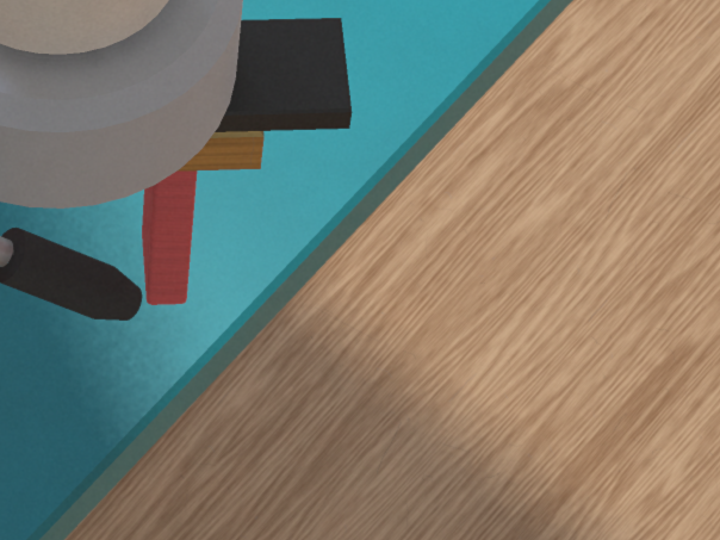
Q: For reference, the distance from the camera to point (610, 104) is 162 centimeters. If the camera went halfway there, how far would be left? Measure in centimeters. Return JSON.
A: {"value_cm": 81}
